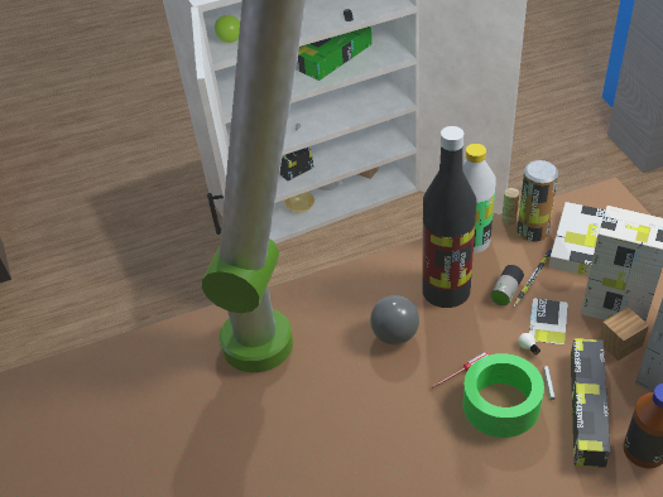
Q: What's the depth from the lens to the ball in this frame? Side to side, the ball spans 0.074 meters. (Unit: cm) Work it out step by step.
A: Real size = 7.4 cm (from the question)
Opposite edges: (370, 319), (418, 319)
Size in pixels = 418 - 370 = 48 px
Focal length ~ 870 px
Depth = focal length * real size / size in pixels = 870 * 7.4 / 48 = 134.1 cm
